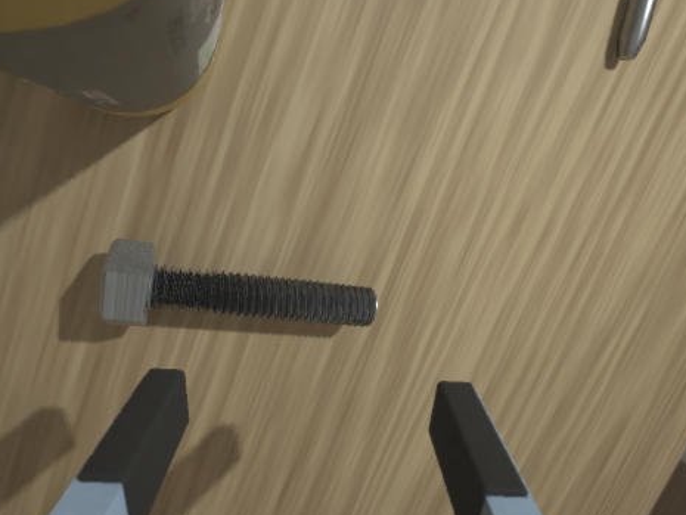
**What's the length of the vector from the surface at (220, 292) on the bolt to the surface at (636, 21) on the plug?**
approx. 7.8 inches

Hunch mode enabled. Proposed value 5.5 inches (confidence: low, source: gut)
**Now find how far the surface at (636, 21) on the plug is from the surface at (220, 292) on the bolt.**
approx. 7.8 inches

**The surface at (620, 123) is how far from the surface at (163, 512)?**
approx. 10.5 inches

